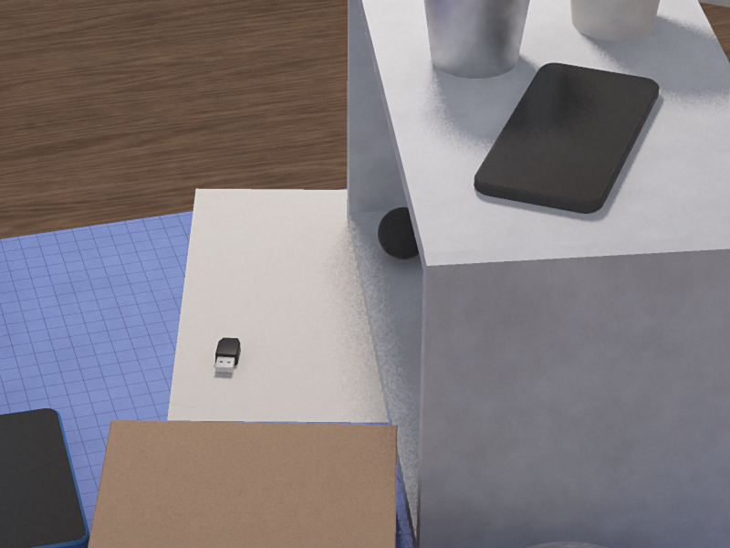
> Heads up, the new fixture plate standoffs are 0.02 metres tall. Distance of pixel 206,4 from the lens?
3.93 metres
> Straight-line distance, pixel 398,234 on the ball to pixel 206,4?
2.33 metres
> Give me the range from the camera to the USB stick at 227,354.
1.58 metres
